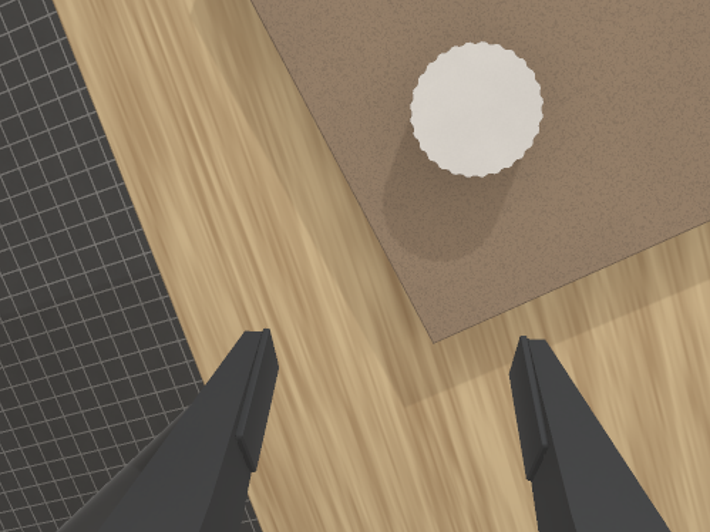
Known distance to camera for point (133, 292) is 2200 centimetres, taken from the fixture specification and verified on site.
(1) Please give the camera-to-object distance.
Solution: It looks closer to 115.7 centimetres, so I'd double-check that 2200 centimetres.
